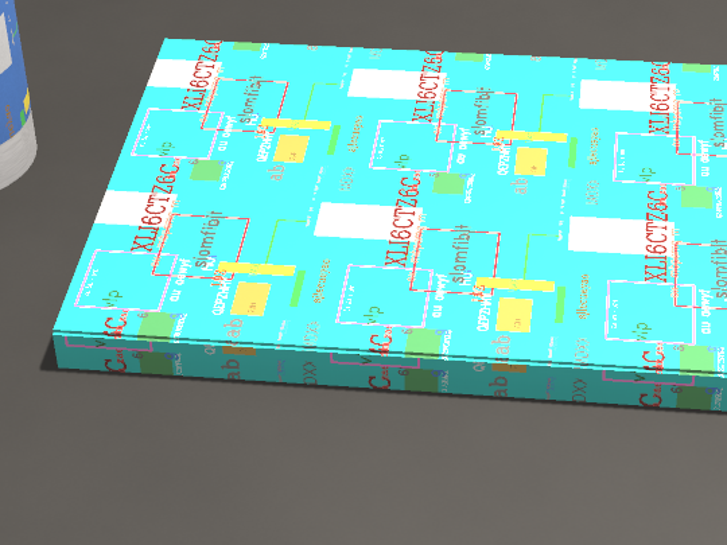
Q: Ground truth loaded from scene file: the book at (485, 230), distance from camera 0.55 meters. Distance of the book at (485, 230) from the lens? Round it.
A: 0.55 meters
